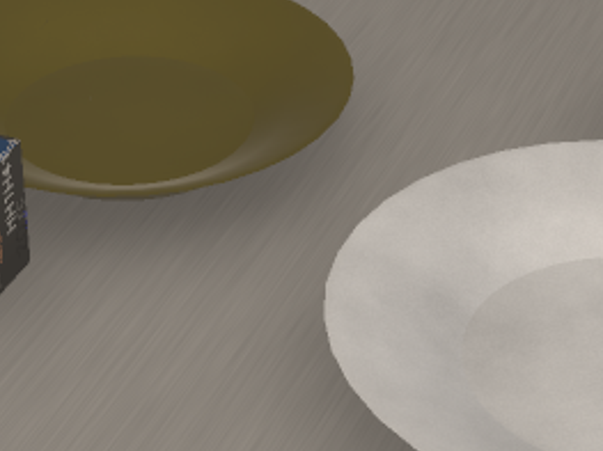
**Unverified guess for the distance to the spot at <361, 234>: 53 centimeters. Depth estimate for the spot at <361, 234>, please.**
About 61.6 centimeters

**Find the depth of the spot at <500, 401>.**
About 58 centimeters

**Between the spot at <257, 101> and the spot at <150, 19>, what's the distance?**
About 6.1 centimeters

